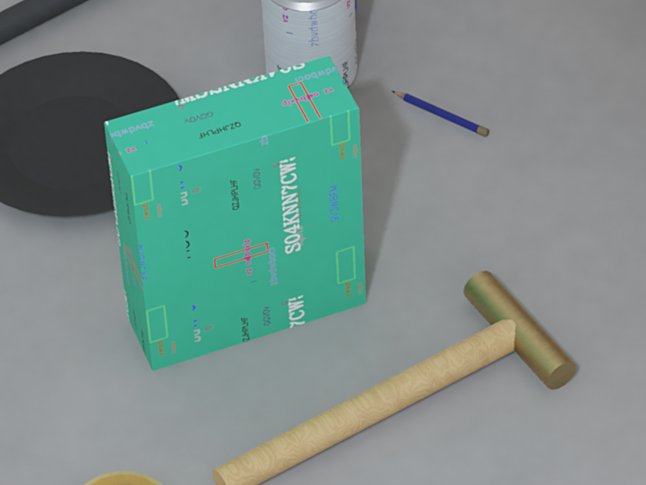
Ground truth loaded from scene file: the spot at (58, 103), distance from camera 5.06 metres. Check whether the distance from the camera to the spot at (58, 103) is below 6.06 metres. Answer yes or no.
yes
